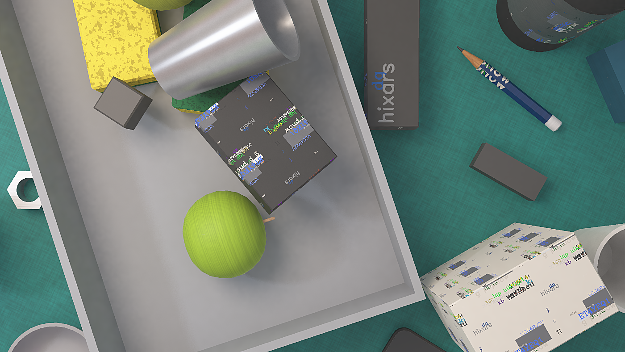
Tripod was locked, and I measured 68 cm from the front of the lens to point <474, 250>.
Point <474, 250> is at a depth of 68 cm.
